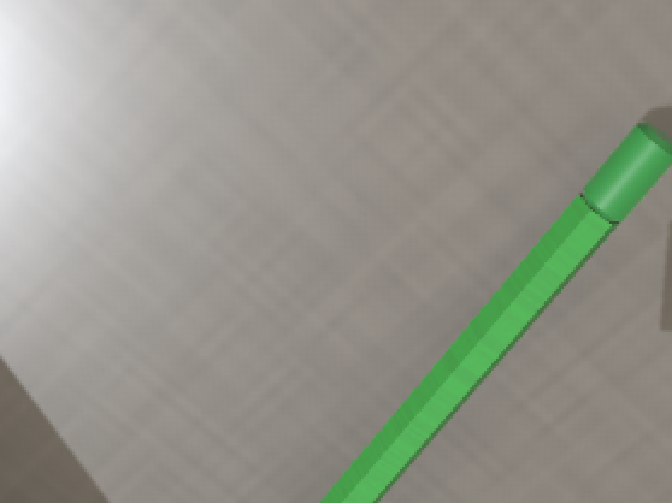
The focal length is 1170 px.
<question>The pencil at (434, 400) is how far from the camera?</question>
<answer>Looks like 7.3 in.</answer>
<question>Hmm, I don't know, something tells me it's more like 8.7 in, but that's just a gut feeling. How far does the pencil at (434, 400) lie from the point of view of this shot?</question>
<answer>Somewhere near 7.3 in.</answer>
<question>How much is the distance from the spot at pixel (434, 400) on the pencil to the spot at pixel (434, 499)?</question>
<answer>They're about 1 in apart.</answer>
